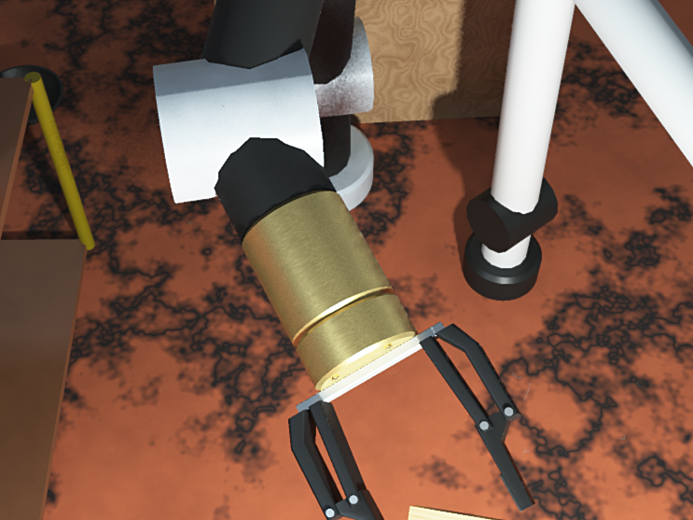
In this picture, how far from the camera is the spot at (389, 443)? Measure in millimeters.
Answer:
882 millimetres
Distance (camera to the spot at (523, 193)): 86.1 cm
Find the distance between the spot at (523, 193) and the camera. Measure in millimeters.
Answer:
861 millimetres
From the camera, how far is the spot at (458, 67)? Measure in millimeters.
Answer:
1041 millimetres
